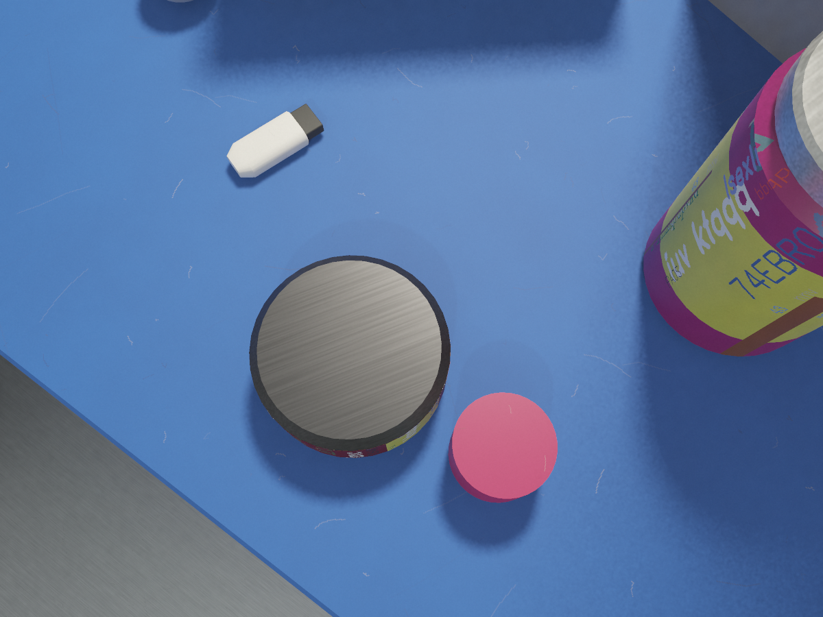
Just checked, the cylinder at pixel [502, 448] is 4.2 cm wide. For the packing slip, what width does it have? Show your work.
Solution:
Actual span = 4.2 cm (your figure)
Answer: 4.2 cm
